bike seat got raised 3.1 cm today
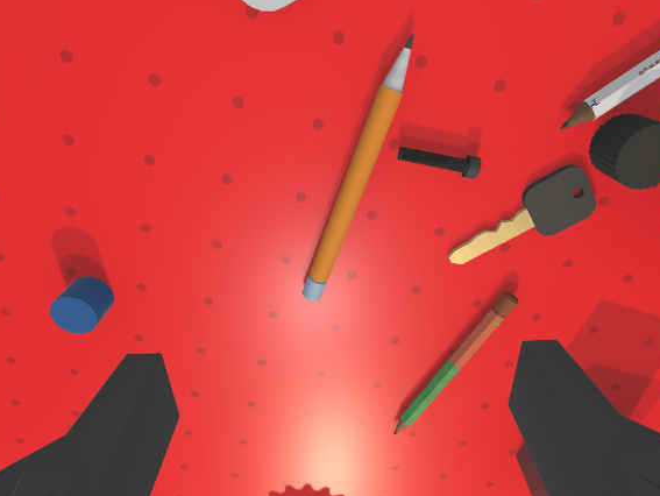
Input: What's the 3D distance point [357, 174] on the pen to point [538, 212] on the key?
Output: 7 cm.
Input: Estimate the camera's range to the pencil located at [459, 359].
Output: 19.1 cm.
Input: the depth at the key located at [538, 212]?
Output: 16.3 cm.
